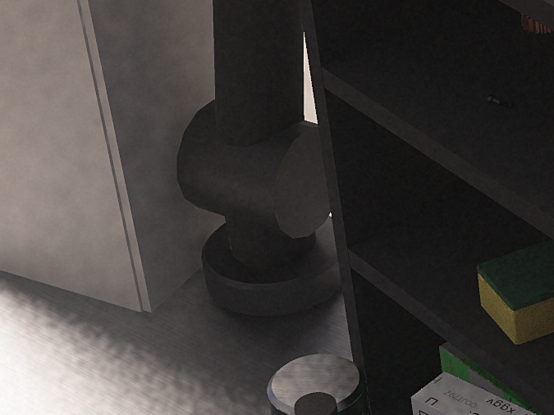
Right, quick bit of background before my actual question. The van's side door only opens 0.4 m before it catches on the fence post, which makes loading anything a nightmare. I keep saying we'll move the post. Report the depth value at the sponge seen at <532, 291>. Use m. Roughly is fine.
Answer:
1.6
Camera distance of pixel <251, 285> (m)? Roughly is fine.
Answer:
1.9
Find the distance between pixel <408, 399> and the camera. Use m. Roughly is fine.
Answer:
1.8
